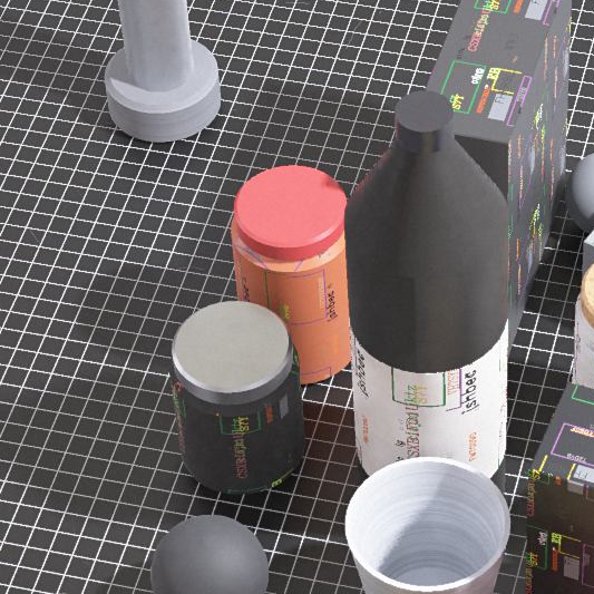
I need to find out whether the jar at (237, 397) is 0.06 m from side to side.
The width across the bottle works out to 0.09 m.
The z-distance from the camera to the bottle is 1.33 m.
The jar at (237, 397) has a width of 0.07 m.
